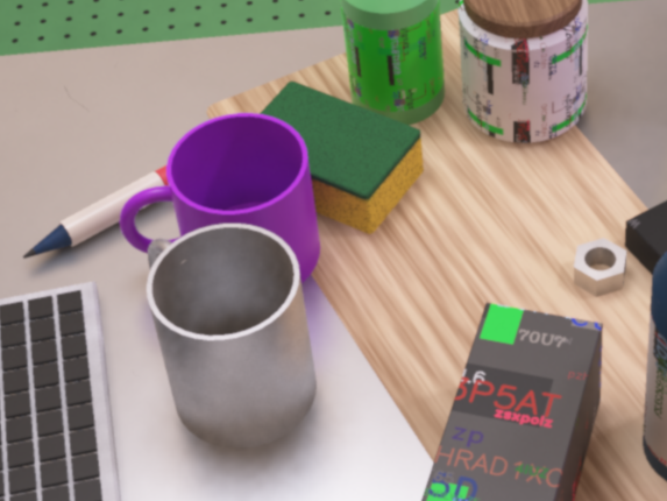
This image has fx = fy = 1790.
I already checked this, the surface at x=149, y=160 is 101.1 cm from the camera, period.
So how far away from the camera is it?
101.1 cm
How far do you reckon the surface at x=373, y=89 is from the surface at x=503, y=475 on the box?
~29.2 cm
